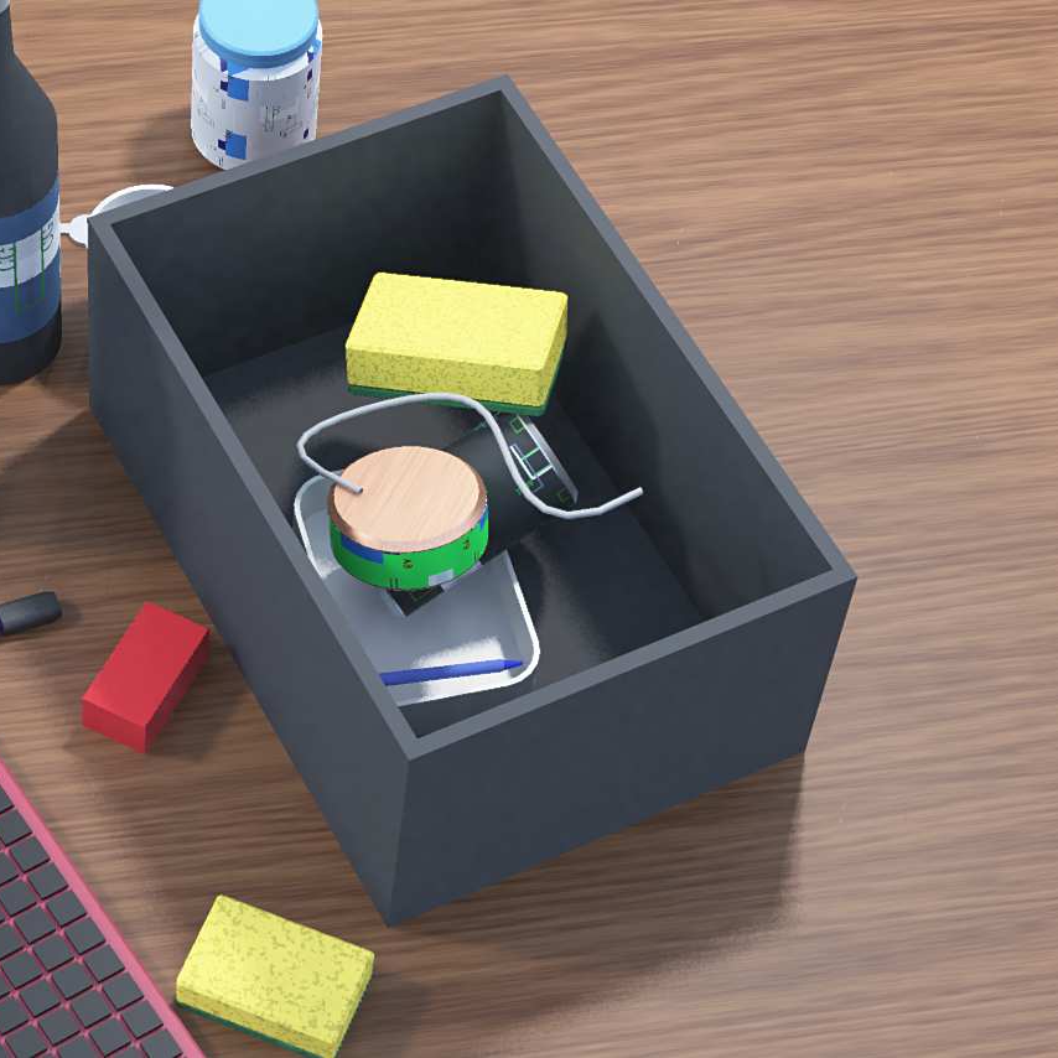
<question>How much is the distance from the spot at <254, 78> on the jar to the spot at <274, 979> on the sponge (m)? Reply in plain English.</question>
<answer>0.57 m</answer>
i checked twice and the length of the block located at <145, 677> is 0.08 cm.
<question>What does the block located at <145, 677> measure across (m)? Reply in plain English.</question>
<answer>I'd estimate 0.04 m.</answer>
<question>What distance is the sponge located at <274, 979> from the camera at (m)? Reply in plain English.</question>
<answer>Approximately 1.8 m.</answer>
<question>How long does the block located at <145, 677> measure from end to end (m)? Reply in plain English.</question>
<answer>I think there's been a mix-up: it looks like 0.08 m, not 0.08 cm.</answer>
